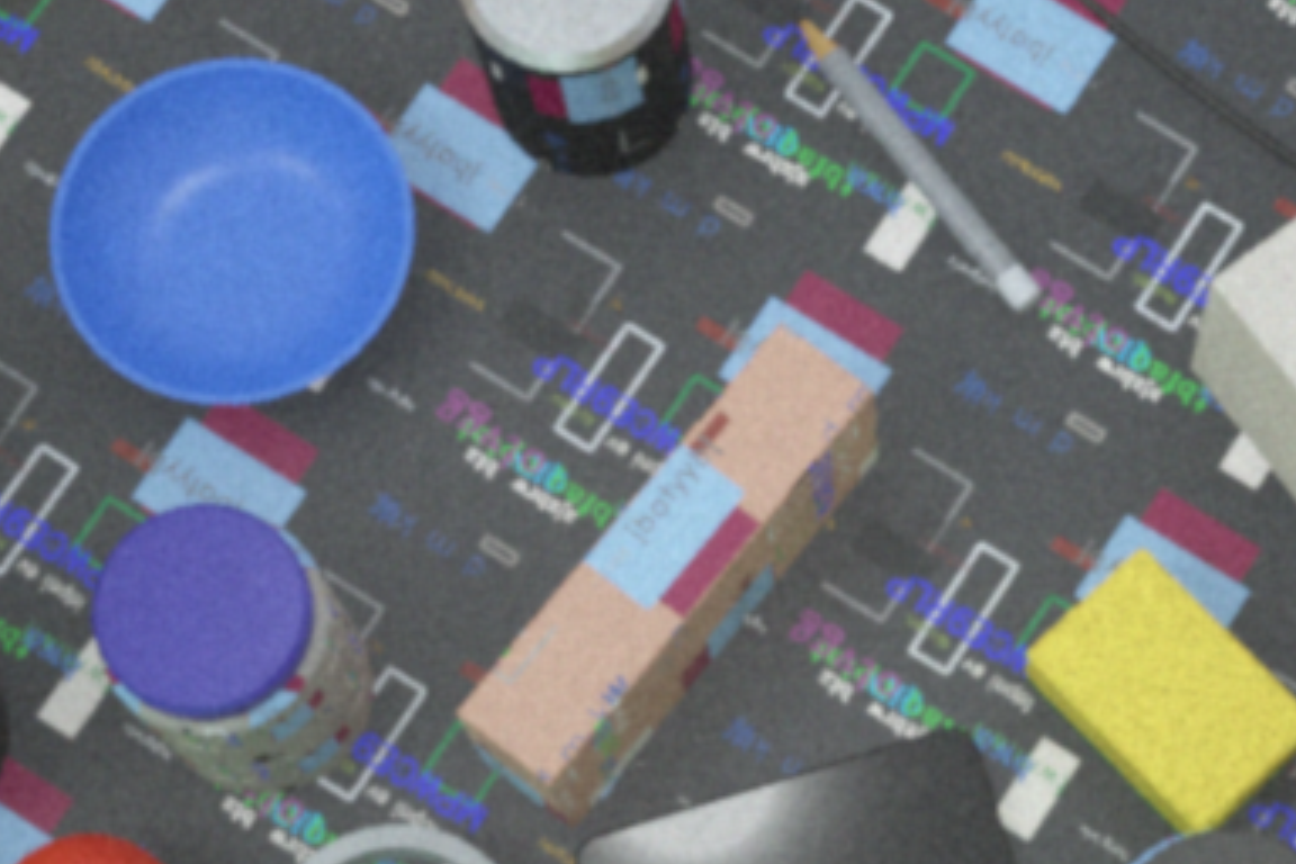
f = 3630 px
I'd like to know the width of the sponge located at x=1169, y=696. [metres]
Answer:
0.06m
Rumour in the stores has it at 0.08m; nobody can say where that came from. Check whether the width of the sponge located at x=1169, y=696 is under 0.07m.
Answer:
Yes
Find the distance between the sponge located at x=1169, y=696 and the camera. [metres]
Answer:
1.25m
